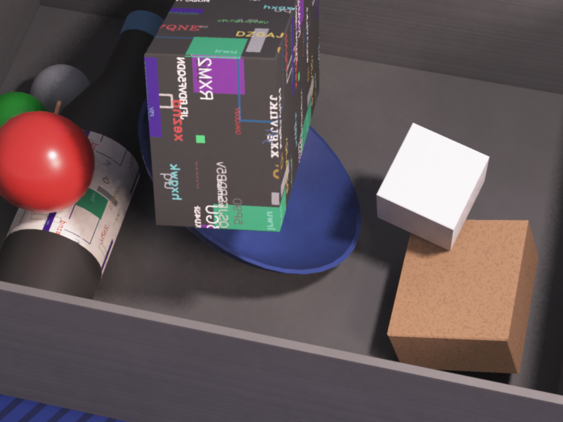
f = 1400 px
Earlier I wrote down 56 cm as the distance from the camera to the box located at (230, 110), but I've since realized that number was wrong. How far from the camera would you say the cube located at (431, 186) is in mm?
767 millimetres
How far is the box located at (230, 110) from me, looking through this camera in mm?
684 millimetres
